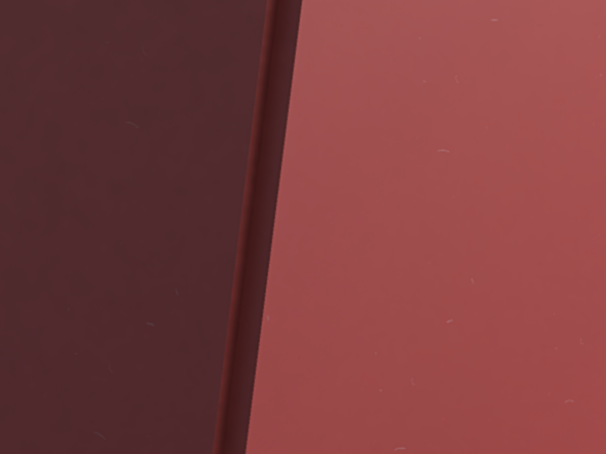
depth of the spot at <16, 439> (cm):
43
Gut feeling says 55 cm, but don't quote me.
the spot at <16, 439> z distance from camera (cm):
43
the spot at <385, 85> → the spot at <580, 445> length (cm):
15
